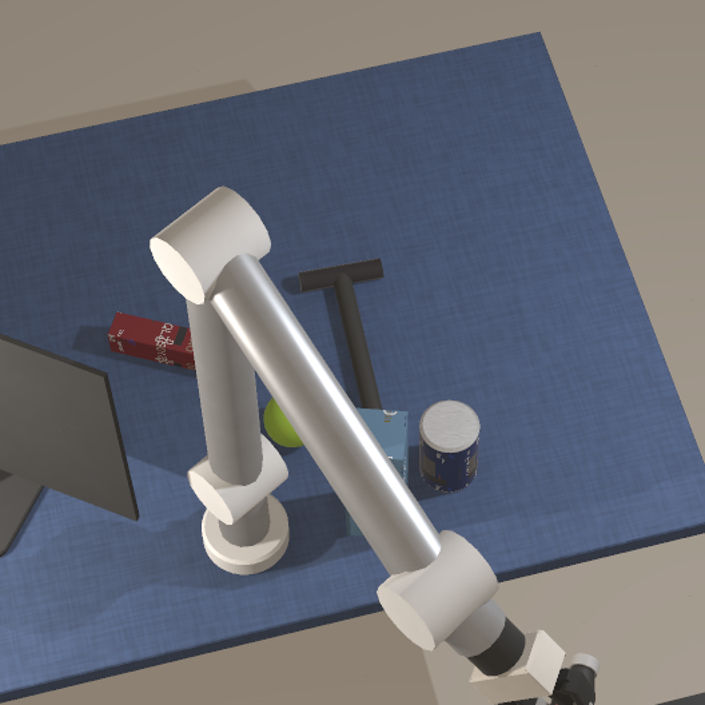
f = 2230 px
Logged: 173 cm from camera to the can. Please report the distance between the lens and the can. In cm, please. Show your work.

Depth = 173.0 cm (as stated)
So the depth is 173.0 cm.
